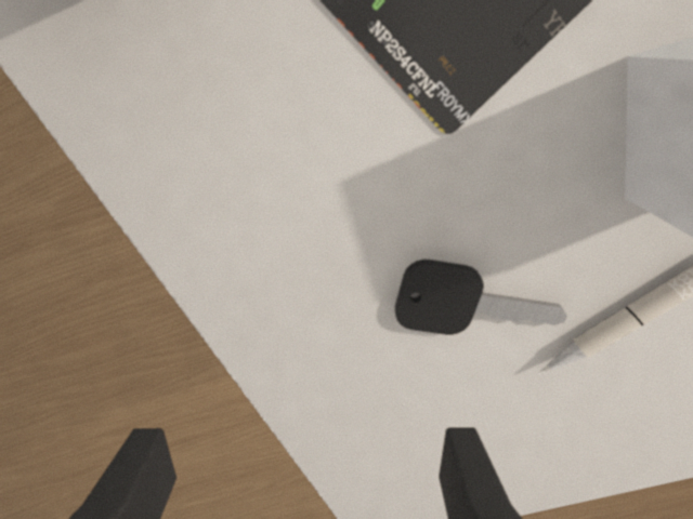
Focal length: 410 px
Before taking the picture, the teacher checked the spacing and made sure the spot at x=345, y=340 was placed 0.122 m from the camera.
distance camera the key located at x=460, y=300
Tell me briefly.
Depth: 0.112 m.
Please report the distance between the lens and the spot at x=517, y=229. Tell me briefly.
0.105 m.
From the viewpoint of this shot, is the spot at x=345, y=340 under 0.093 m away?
no
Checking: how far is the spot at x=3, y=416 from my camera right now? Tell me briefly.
0.986 m.
